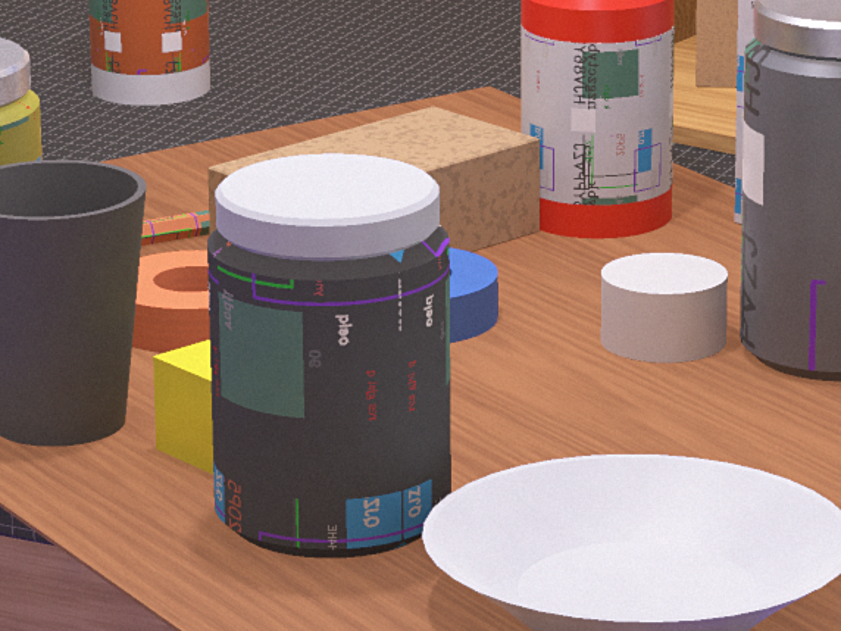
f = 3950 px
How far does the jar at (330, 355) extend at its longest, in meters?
Around 0.14 metres.
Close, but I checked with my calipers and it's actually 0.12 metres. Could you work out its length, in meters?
0.12 metres.
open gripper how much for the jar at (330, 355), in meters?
Around 0.07 metres.
